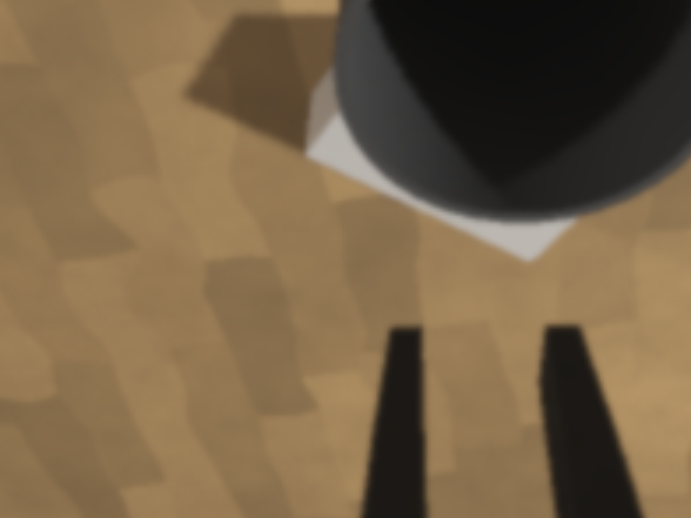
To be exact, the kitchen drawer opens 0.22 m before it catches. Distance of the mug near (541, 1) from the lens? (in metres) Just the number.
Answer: 0.276
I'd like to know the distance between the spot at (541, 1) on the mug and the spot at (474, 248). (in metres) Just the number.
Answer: 0.13
